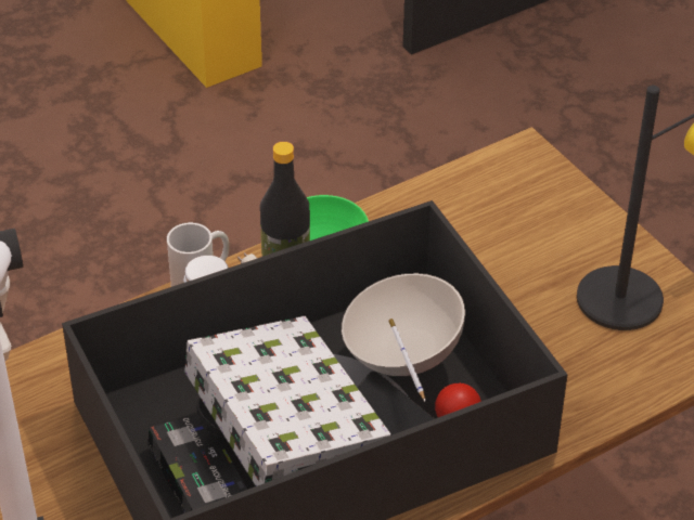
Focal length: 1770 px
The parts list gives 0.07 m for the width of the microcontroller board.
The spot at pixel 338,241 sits 2.66 m from the camera.
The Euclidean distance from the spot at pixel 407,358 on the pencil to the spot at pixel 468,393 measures 0.11 m.
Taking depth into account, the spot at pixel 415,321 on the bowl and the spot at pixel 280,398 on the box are 0.32 m apart.
